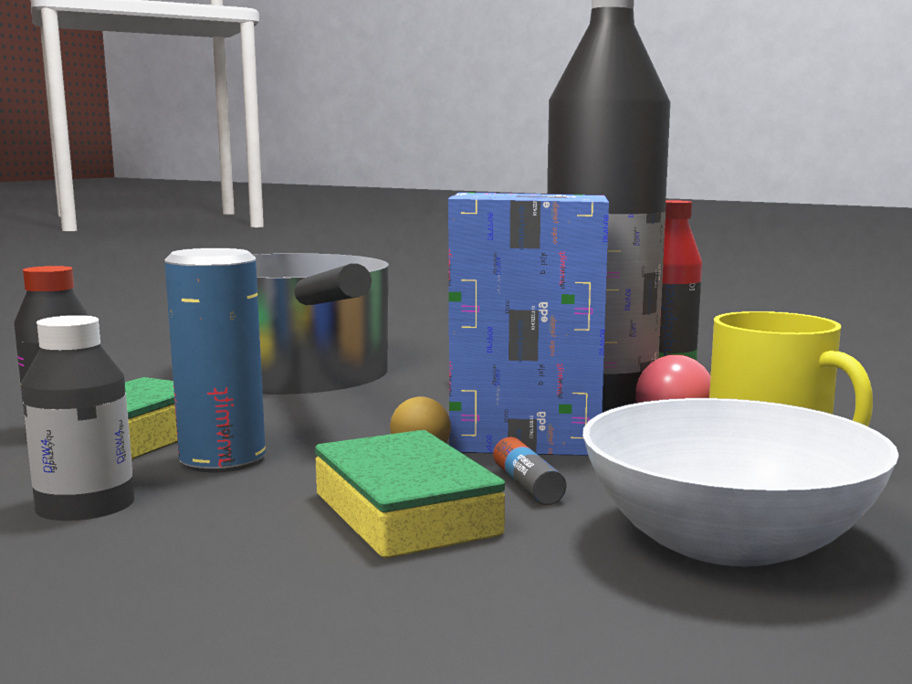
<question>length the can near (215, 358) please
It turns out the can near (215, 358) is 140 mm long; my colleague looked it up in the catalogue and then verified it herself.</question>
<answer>140 mm</answer>
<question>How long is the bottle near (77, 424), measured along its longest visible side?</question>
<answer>113 mm</answer>
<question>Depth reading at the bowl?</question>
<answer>605 mm</answer>
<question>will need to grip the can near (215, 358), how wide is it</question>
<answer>53 mm</answer>
